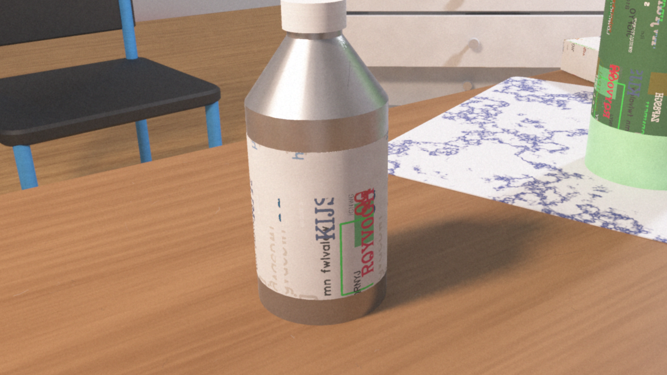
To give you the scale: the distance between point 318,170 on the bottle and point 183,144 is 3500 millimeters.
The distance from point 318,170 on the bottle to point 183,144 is 3500 millimeters.
